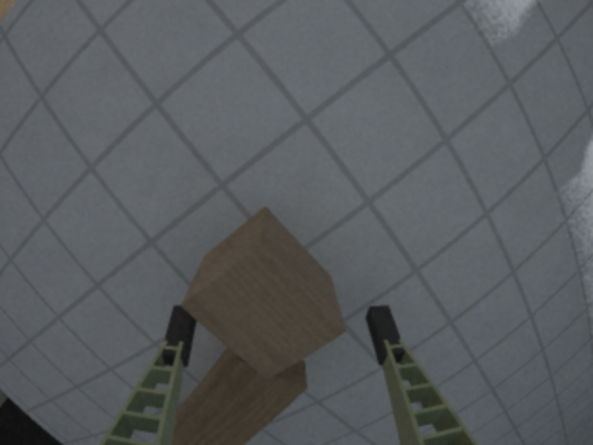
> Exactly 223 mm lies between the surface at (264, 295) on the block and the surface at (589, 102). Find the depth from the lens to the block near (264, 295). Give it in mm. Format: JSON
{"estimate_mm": 130}
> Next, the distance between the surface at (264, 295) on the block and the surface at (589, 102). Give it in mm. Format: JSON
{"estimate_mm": 223}
